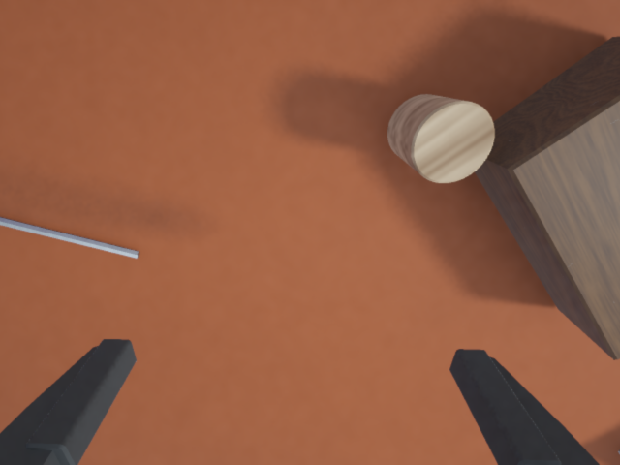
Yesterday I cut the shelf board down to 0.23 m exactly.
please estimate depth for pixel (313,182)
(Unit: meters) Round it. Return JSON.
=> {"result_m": 0.12}
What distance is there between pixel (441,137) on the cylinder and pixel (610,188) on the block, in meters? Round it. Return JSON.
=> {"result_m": 0.05}
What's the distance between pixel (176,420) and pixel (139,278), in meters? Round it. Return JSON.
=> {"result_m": 0.1}
